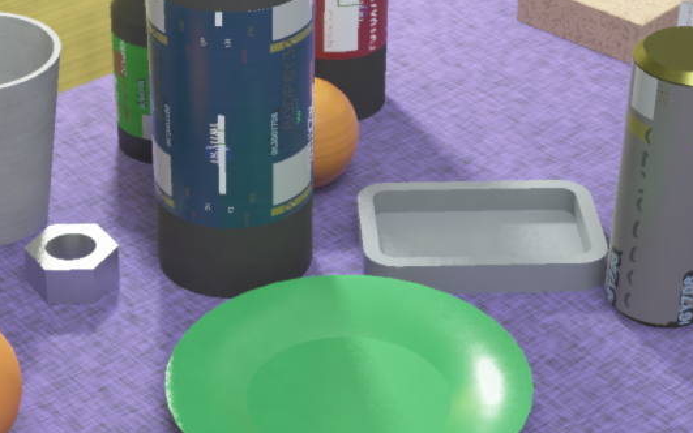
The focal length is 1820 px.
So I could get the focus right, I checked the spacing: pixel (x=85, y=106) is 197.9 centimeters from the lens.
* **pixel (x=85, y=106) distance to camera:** 197.9 centimeters
